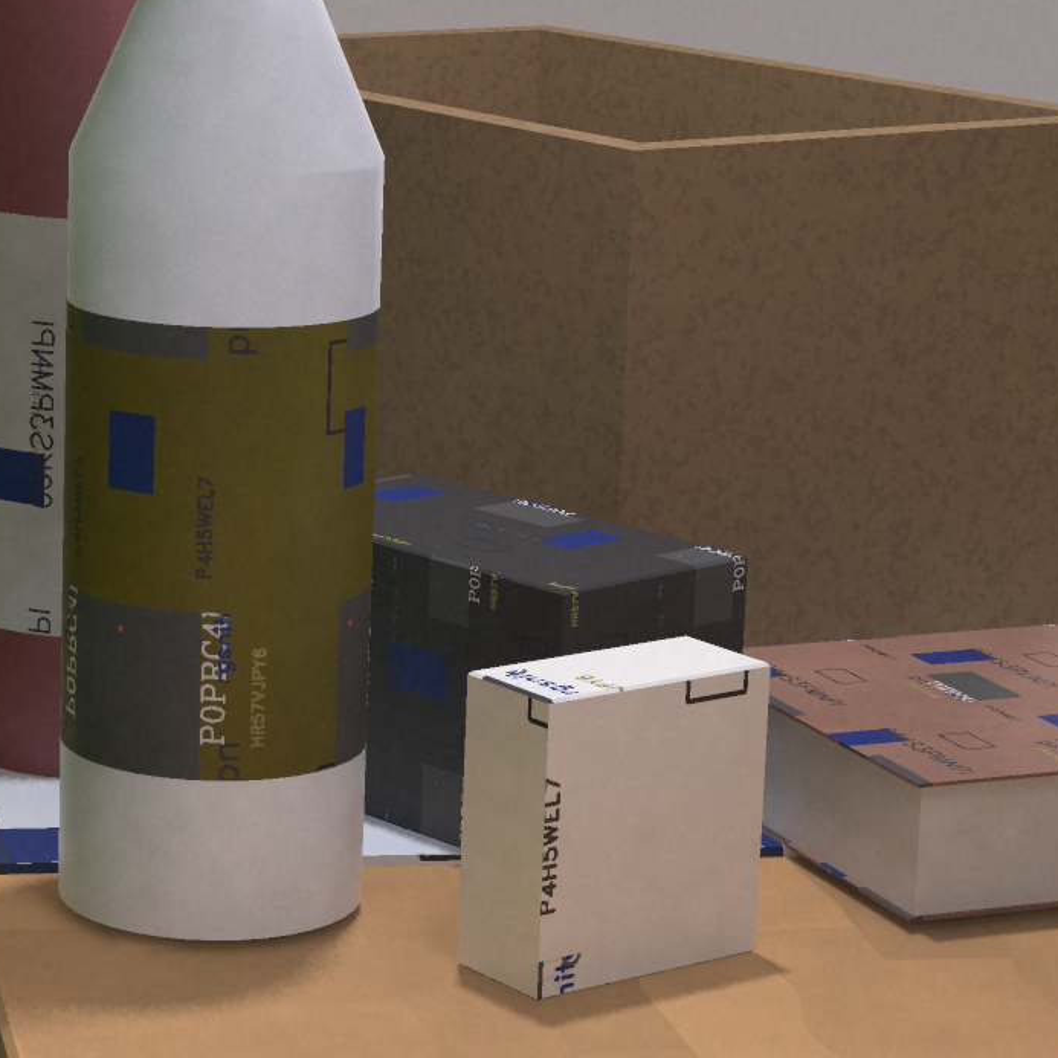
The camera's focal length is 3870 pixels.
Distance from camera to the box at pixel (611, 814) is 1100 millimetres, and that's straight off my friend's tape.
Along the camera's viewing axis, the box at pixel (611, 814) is 1100 millimetres out.
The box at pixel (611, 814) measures 91 millimetres across.
